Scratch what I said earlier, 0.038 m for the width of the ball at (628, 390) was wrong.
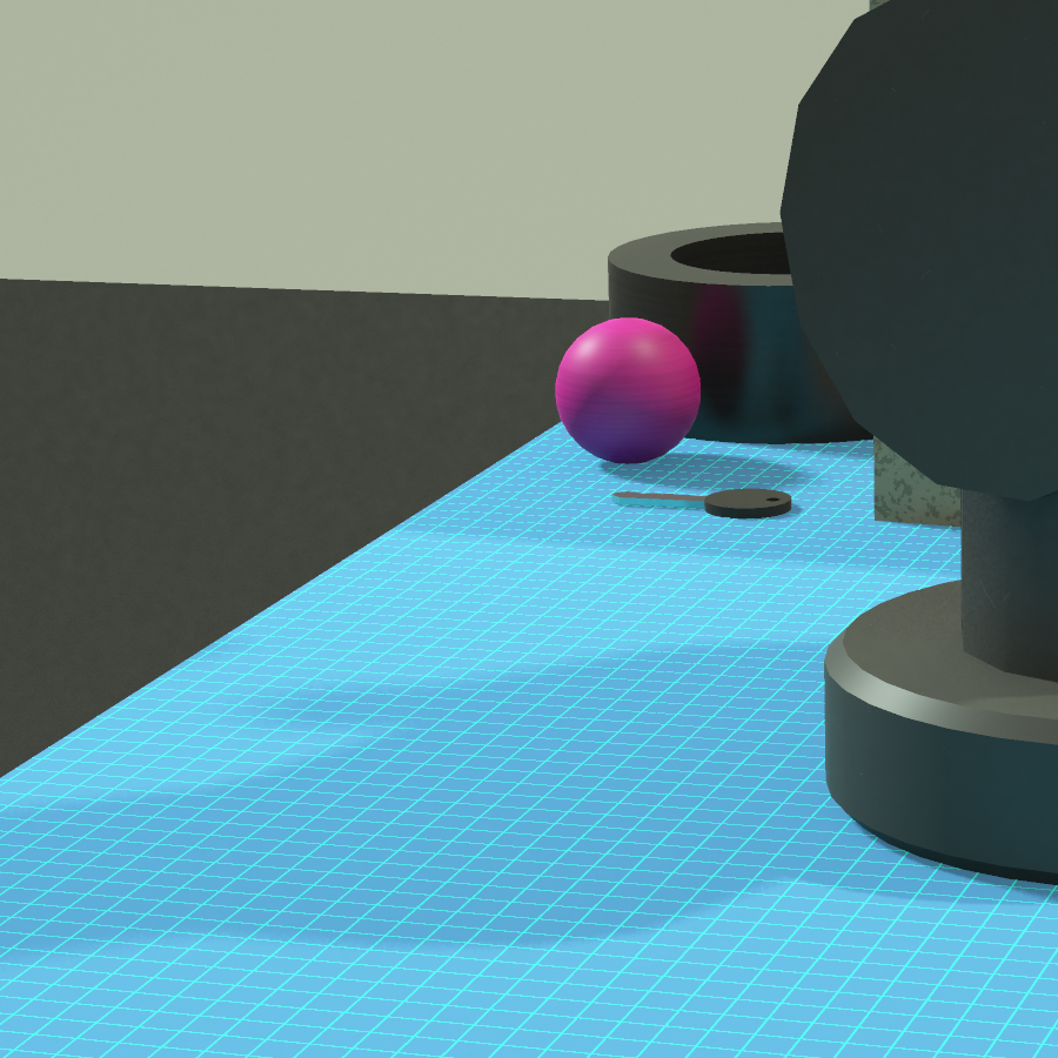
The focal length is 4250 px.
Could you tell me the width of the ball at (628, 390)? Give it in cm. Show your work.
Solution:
Distance ≈ 123.7 cm
Endpoints: (576, 441), (679, 339)
Span in pixels = √((679 - 576)² + (441 - 339)²) = 145 px
Actual span = distance · span in pixels / focal length = 123.7 · 145 / 4250 = 4.2 cm
